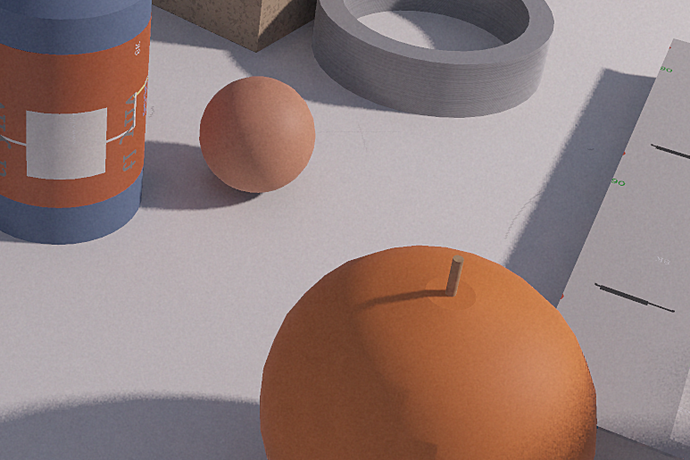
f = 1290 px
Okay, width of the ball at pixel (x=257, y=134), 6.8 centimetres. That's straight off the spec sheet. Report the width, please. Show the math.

Physical size = 6.8 cm (given)
So the width is 6.8 cm.
